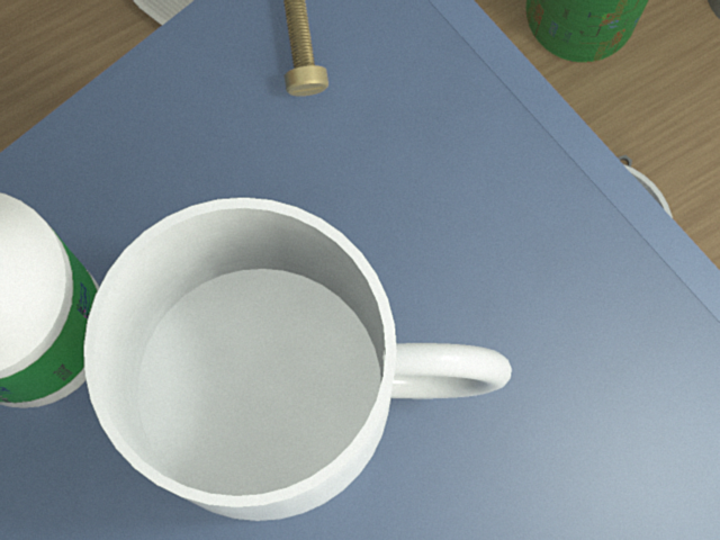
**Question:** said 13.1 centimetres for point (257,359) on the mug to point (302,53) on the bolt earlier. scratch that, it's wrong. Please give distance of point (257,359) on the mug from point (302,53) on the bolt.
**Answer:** 10.9 centimetres

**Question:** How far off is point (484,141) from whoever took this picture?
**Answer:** 55.9 centimetres

